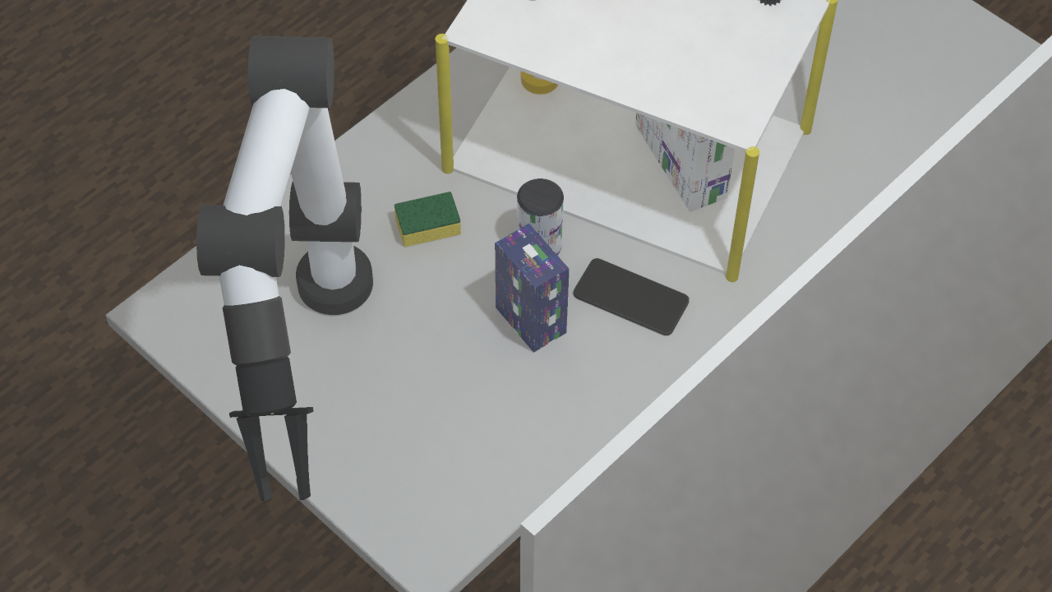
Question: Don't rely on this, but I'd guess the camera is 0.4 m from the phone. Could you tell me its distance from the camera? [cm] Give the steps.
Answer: Real size ≈ 15.4 cm
Opposite edges: (582, 276), (680, 317)
Apparent size = √((680 − 582)² + (317 − 276)²) = 106 px
Focal length ≈ 1930 px
Depth = focal length × real size ÷ apparent size = 1930 × 15.4 ÷ 106 = 280.4 cm
